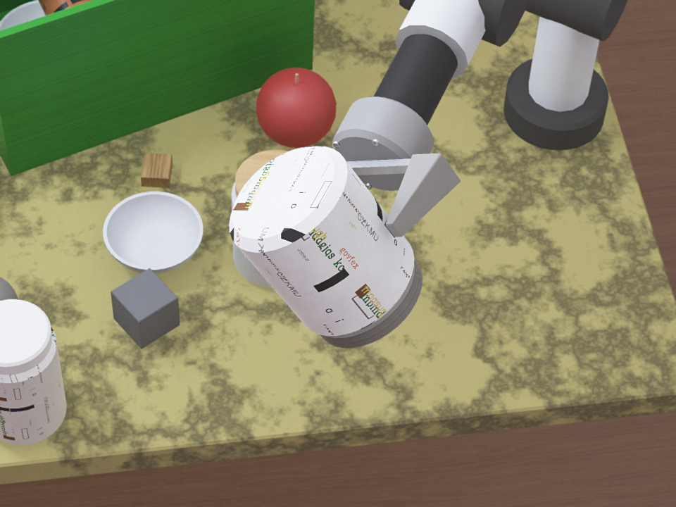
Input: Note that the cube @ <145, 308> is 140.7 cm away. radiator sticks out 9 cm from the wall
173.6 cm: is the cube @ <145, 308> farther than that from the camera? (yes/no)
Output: No
